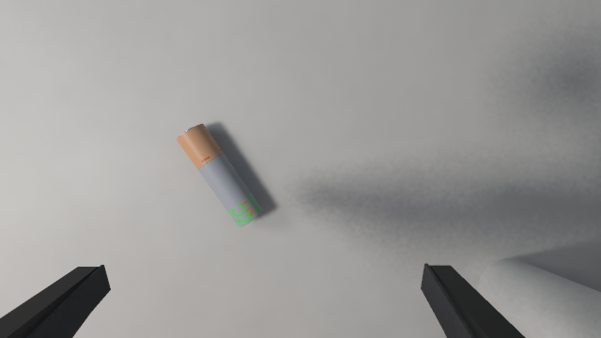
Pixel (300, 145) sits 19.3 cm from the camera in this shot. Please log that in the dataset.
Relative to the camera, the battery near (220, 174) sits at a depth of 17.1 cm.
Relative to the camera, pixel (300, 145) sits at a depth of 19.3 cm.
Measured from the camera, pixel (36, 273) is 18.3 cm away.
